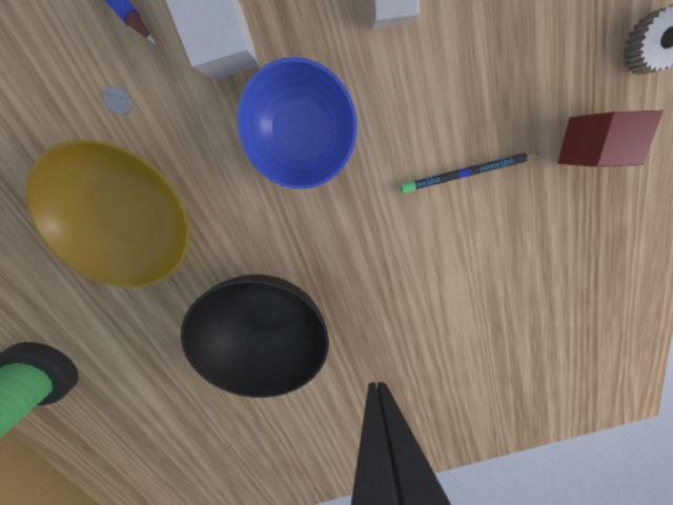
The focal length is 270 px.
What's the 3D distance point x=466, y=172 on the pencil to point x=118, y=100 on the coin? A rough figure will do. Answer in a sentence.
Between point x=466, y=172 on the pencil and point x=118, y=100 on the coin, the distance is 34 cm.
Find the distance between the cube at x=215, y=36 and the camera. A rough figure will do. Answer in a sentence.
Measured from the camera, the cube at x=215, y=36 is 20 cm away.
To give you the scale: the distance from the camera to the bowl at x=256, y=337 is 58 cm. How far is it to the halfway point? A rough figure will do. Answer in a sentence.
Going by the figure you gave, it's 29 cm.
